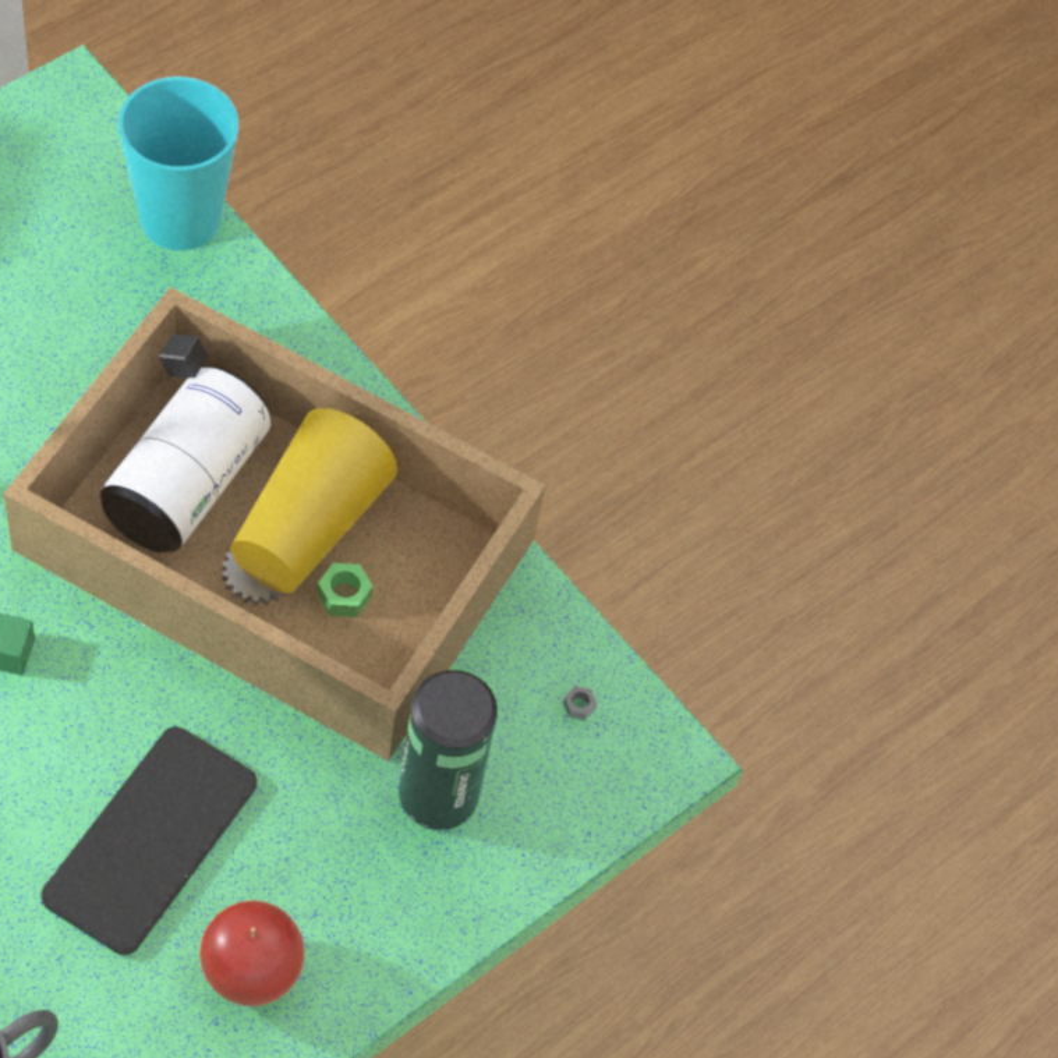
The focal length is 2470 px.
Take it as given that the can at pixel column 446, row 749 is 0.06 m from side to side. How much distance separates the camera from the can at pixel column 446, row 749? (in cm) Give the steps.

Physical size = 6.0 cm, as given
Edge pixels: (406, 741), (486, 758)
Size in pixels = √((486 − 406)² + (758 − 741)²) = 82 px
Depth = focal length × physical size ÷ size in pixels = 2470 × 6.0 ÷ 82 = 180.7 cm
